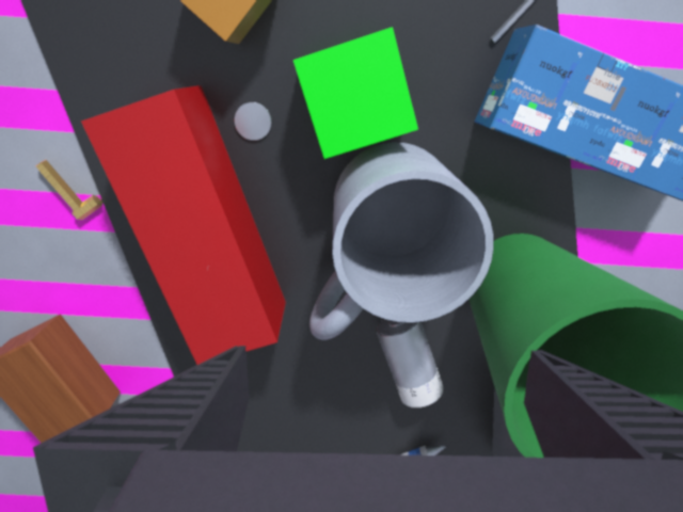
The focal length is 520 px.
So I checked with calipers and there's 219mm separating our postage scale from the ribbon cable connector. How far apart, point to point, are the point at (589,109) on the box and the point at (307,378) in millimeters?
I get 214mm.
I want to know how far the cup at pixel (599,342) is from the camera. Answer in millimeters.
I'd say 259mm.
